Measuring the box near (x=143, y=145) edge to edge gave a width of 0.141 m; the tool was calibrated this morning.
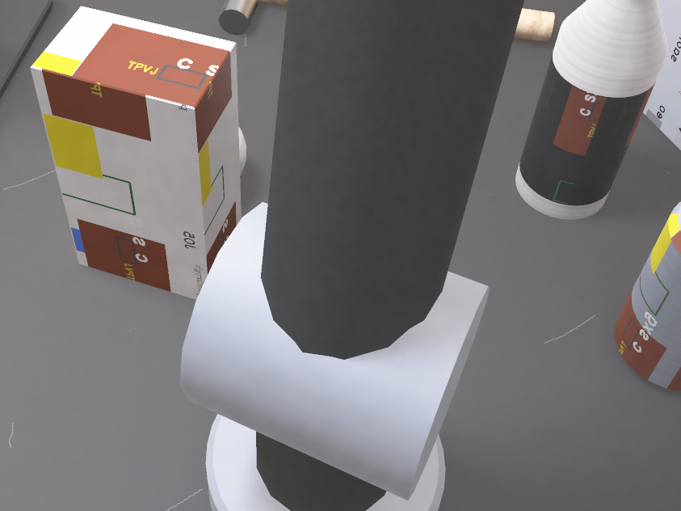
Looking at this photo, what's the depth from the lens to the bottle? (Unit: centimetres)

70.7 centimetres

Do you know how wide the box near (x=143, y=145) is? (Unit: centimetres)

14.1 centimetres

